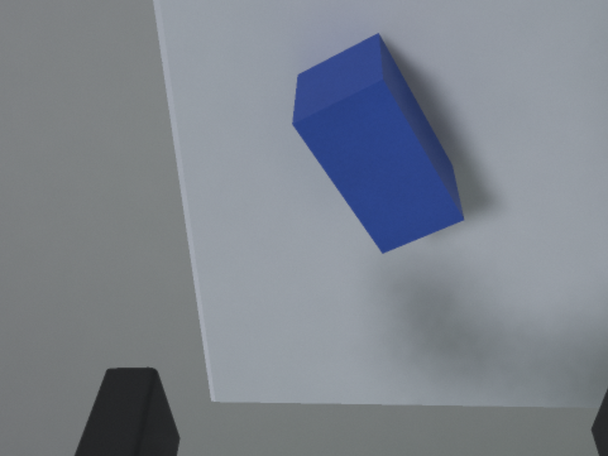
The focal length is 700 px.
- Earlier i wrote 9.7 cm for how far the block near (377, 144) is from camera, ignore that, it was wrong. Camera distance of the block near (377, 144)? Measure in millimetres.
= 153
